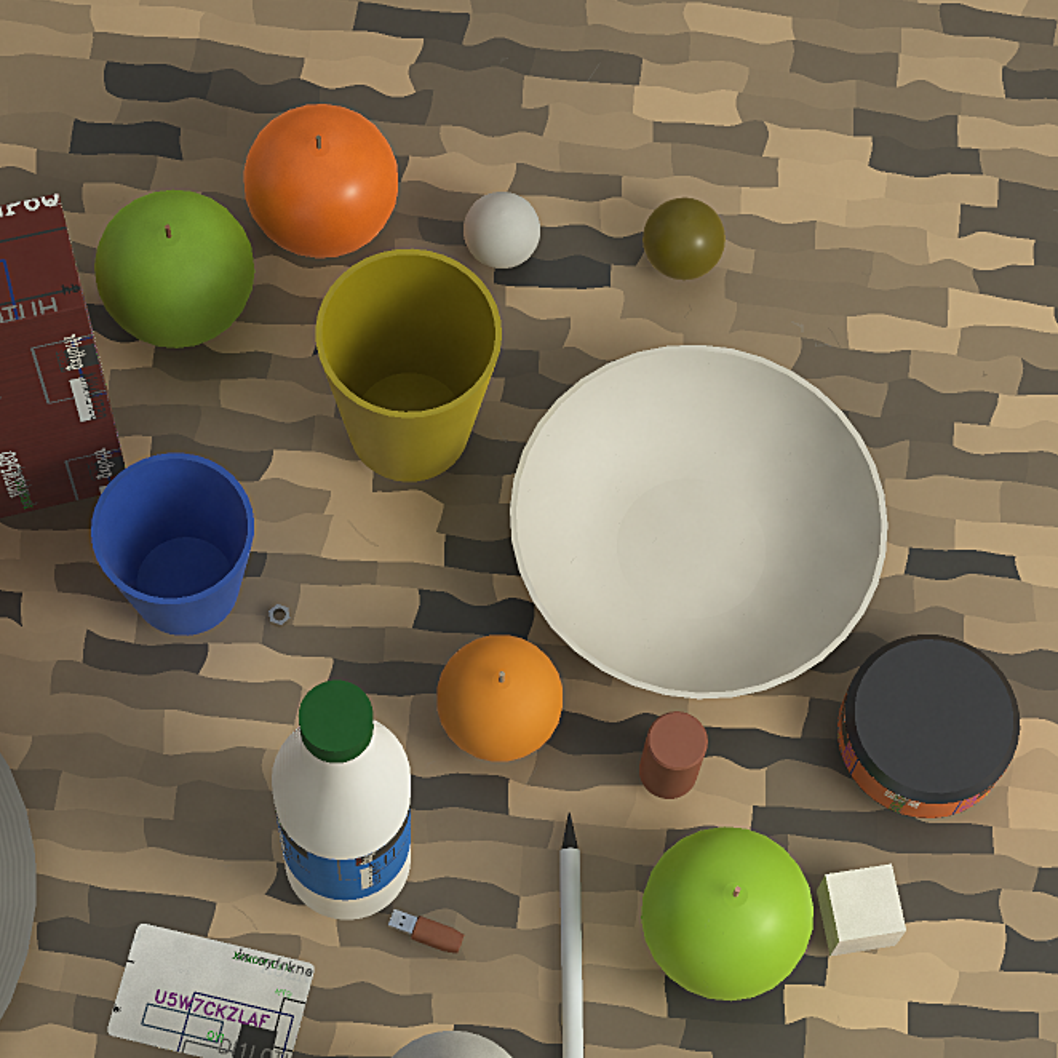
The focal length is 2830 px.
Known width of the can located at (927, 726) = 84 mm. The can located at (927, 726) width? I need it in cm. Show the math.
True size ≈ 8.4 cm (from the question)
So the width is 8.4 cm.
